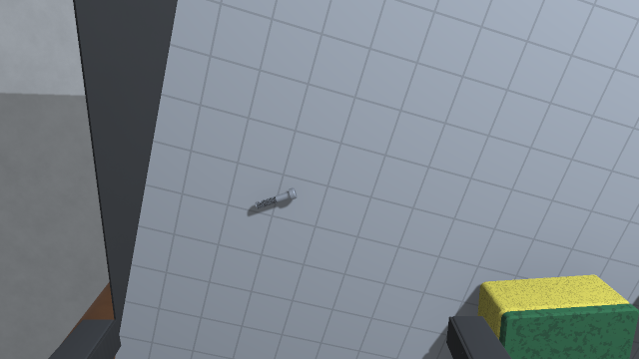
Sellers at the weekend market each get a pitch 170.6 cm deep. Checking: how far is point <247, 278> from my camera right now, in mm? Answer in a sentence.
The depth is 259 millimeters.
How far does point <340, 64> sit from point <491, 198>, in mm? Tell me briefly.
Around 114 millimeters.
